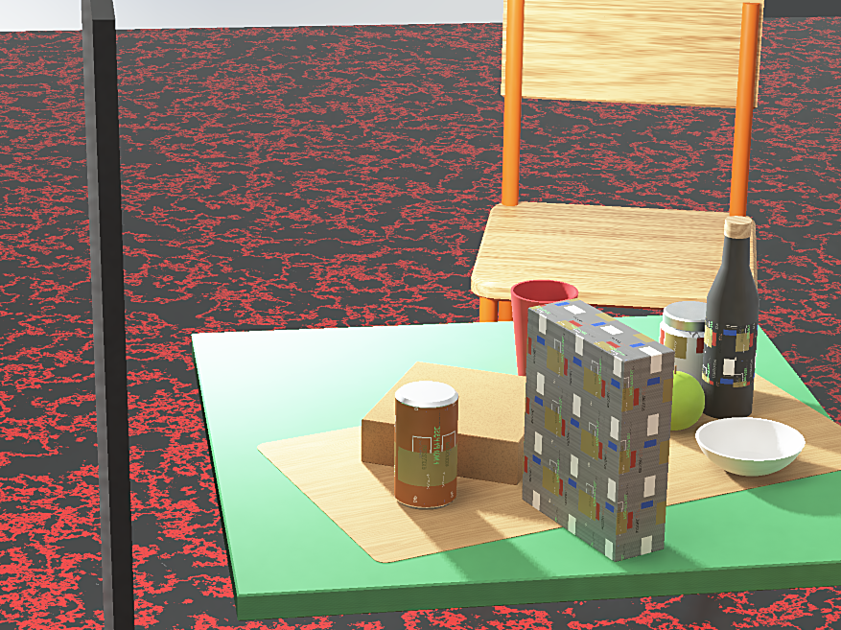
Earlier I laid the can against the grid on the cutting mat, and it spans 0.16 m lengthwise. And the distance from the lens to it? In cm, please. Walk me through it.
True size ≈ 16.0 cm (from the question)
Opposite edges: (424, 509), (427, 381)
Apparent size = √((427 - 424)² + (509 - 381)²) = 128 px
Focal length ≈ 2460 px
Distance = focal length × true size / apparent size = 2460 × 16.0 / 128 = 307.5 cm
